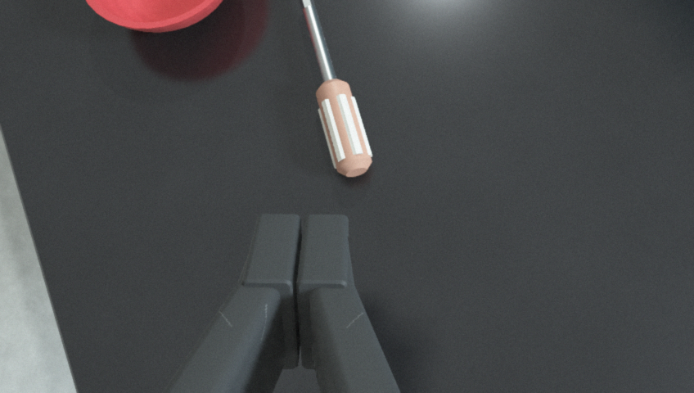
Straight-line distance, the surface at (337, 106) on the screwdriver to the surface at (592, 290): 125 millimeters.
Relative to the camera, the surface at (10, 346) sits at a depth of 1179 millimeters.
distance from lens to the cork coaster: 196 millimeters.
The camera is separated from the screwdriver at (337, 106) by 221 millimeters.
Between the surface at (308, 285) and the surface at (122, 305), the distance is 156 millimeters.
